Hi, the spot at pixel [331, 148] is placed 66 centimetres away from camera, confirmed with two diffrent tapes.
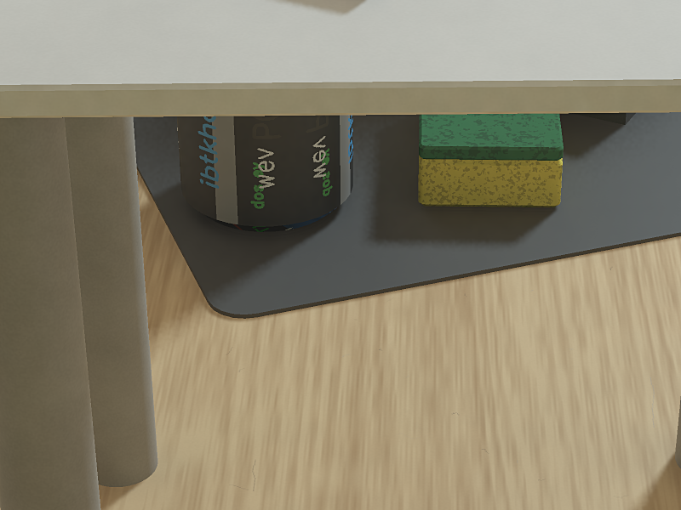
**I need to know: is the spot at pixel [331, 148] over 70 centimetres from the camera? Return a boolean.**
False

